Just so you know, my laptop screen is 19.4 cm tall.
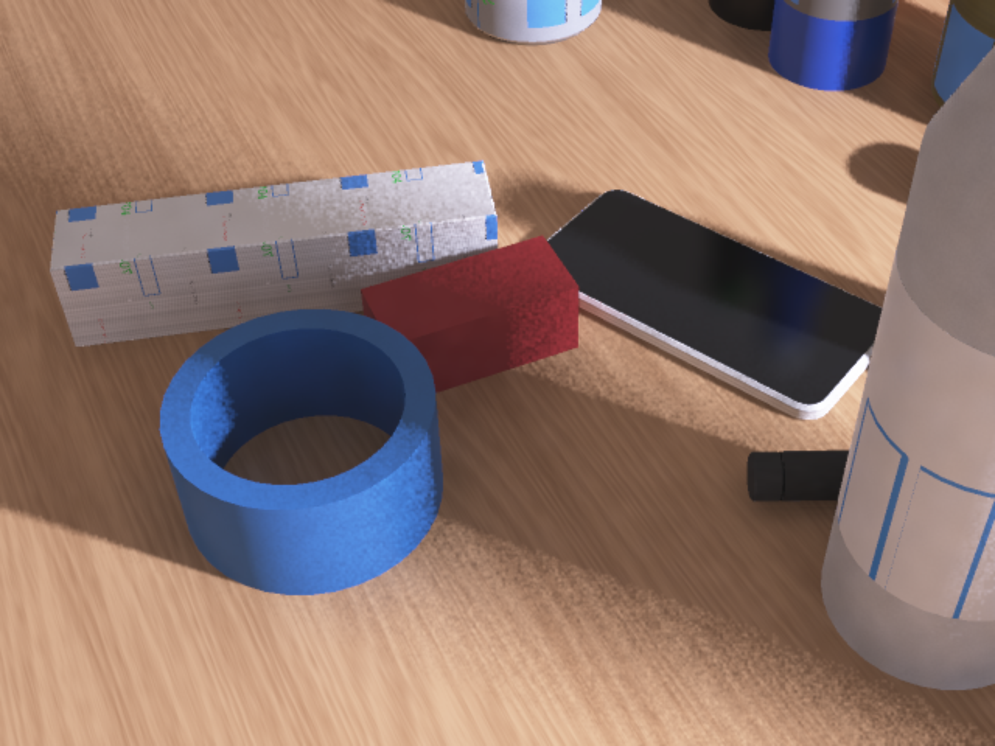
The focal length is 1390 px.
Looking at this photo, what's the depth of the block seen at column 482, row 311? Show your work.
Actual size: about 7.1 cm
Edges: (407, 338), (577, 287)
Apparent size = sqrt((577 - 407)^2 + (338 - 287)^2) = 177 px
Distance = focal length * actual size / apparent size = 1390 * 7.1 / 177 = 55.8 cm
